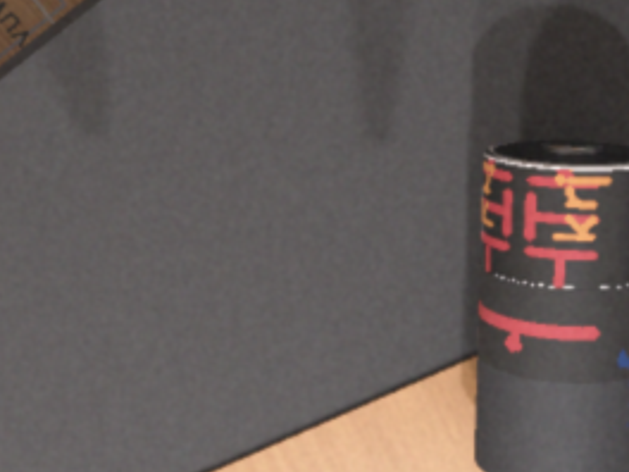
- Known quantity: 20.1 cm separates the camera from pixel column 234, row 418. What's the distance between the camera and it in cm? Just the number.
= 20.1
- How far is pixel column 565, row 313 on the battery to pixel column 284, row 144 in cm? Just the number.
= 4.8
